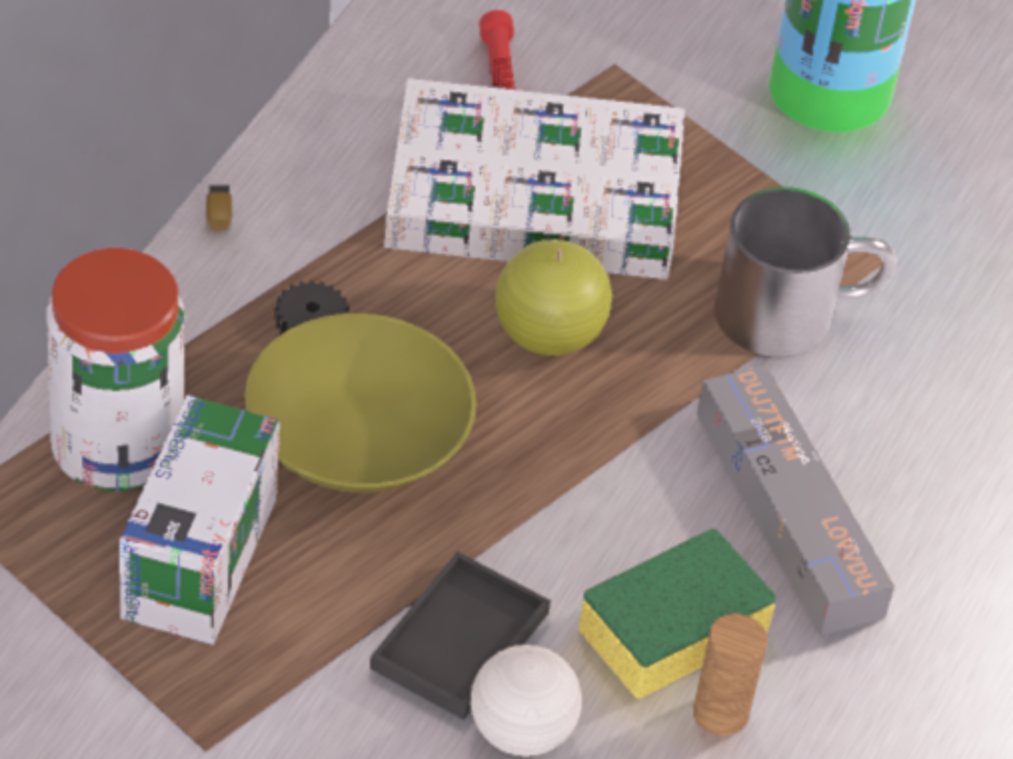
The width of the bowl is 15 cm.
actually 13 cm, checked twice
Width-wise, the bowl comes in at 13 cm.
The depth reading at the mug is 192 cm.
